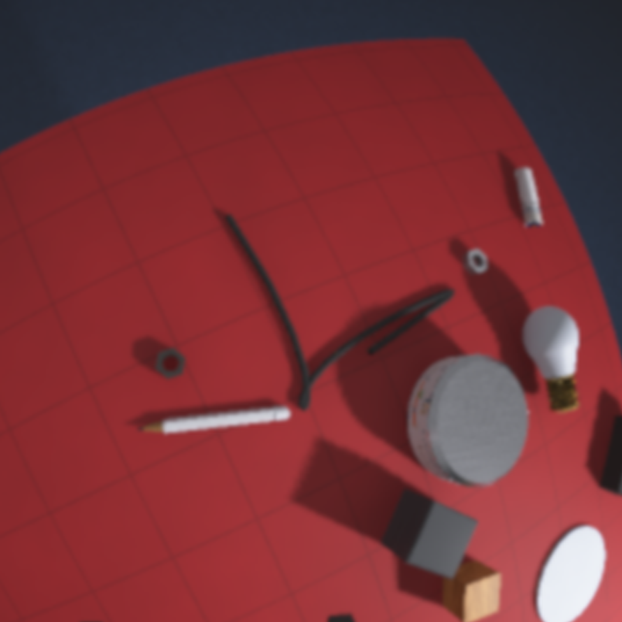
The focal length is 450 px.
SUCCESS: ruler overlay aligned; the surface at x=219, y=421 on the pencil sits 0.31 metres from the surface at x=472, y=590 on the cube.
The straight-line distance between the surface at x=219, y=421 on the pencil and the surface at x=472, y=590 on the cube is 0.31 metres.
